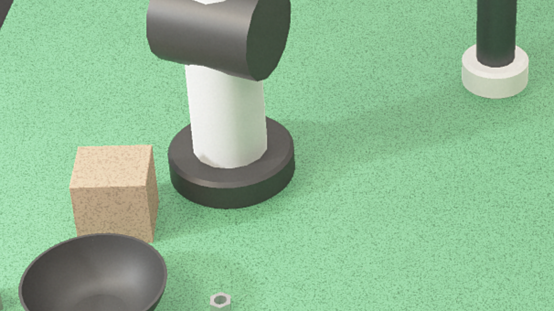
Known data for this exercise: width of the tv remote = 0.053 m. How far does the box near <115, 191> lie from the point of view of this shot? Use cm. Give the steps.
Actual size ≈ 8.8 cm
Edge pixels: (70, 196), (157, 193)
Size in pixels = √((157 − 70)² + (196 − 193)²) = 87 px
Focal length ≈ 1600 px
Distance from the camera = focal length × actual size ÷ size in pixels = 1600 × 8.8 ÷ 87 = 161.8 cm
